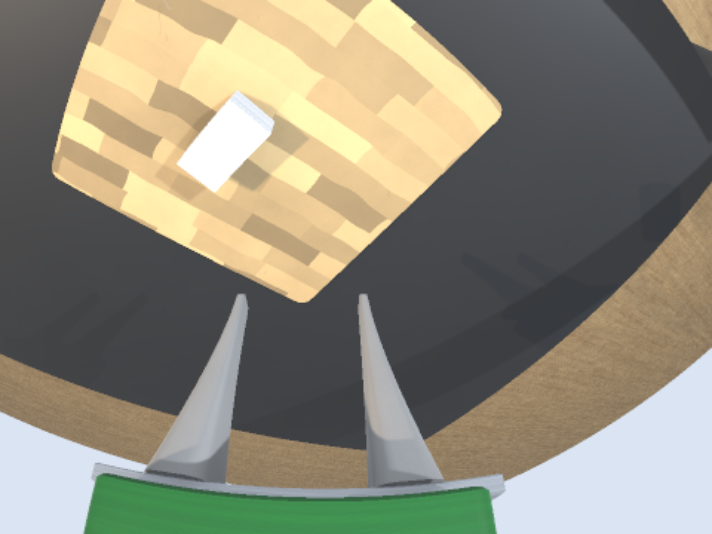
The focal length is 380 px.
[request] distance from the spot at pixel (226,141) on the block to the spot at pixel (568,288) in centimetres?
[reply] 36.2cm
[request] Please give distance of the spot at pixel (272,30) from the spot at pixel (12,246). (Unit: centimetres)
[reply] 33.8cm
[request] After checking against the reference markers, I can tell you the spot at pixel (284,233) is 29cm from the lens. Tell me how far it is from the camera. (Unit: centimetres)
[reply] 29cm
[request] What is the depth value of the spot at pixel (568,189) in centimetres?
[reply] 28cm
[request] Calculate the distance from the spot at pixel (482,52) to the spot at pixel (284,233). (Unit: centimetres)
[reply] 19.7cm
